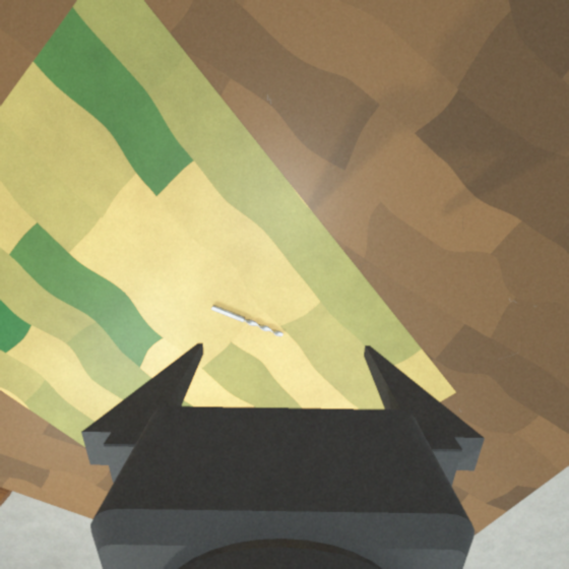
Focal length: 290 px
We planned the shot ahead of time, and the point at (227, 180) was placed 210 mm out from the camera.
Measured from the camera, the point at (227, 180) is 210 mm away.
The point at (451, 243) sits 227 mm from the camera.
